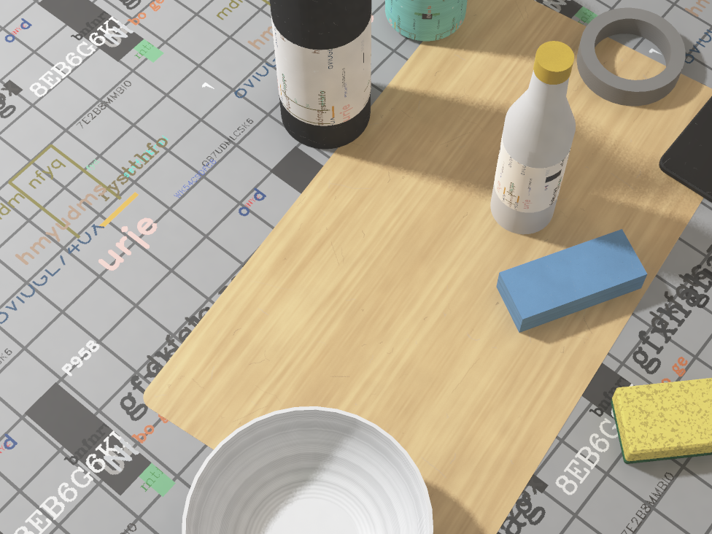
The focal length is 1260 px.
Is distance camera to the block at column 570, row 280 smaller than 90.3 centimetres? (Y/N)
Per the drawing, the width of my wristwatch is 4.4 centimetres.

N

